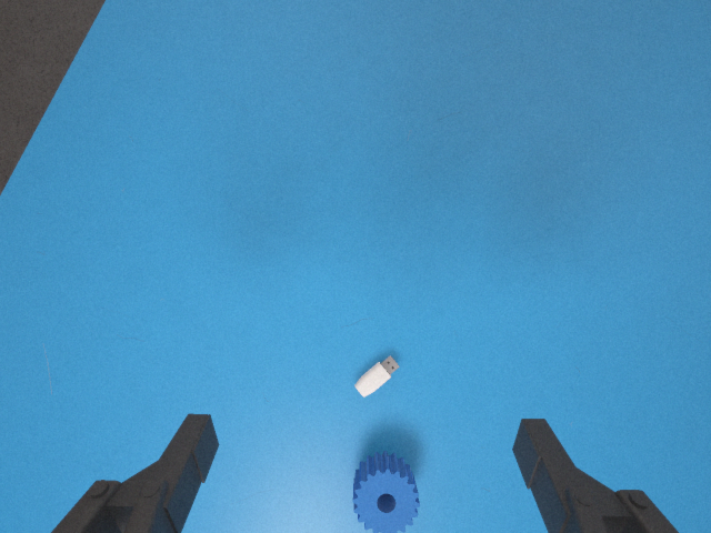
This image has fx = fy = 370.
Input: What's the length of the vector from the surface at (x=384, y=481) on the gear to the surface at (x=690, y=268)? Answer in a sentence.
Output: It comes to 202 mm.
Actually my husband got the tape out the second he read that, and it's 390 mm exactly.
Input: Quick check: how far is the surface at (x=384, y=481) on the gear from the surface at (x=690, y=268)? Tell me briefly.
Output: Using the given value, 390 mm.
